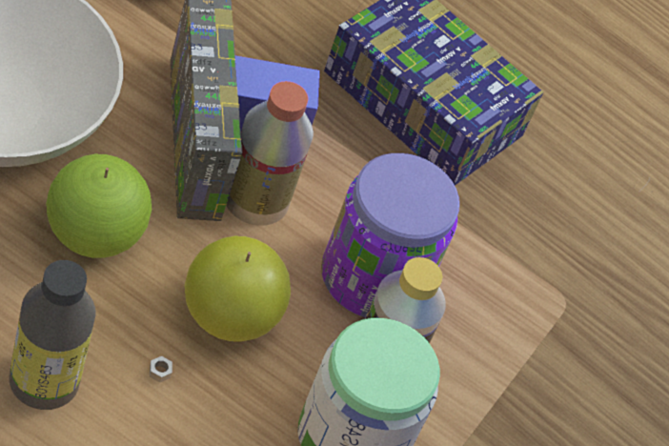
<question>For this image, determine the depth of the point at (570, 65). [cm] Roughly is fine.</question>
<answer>178 centimeters</answer>
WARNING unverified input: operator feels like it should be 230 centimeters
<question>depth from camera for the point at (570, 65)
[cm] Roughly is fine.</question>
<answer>178 centimeters</answer>
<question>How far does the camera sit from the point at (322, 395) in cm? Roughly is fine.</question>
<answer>141 centimeters</answer>
